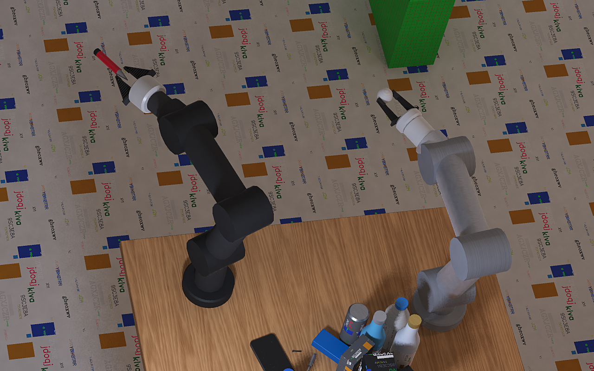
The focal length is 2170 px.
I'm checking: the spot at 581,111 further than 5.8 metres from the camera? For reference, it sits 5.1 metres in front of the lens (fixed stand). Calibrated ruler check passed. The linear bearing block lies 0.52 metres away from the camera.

No.

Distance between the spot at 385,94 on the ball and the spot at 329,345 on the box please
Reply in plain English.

A string stretched from the spot at 385,94 on the ball to the spot at 329,345 on the box would measure 0.5 metres.

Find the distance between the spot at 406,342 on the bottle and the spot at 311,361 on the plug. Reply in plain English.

From the spot at 406,342 on the bottle to the spot at 311,361 on the plug it is 0.2 metres.

